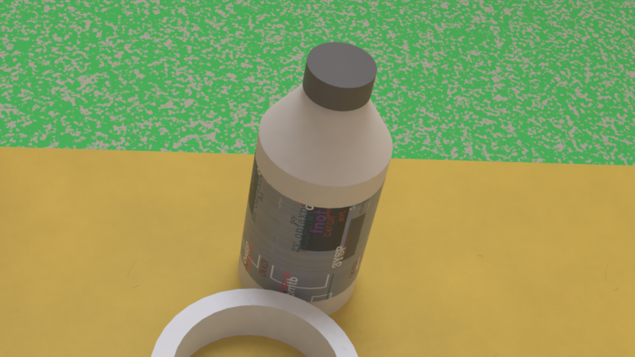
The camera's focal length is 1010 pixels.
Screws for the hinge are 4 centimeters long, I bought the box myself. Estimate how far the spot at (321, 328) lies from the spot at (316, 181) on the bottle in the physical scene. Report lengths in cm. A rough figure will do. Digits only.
8
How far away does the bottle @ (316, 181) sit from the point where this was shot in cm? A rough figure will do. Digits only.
43
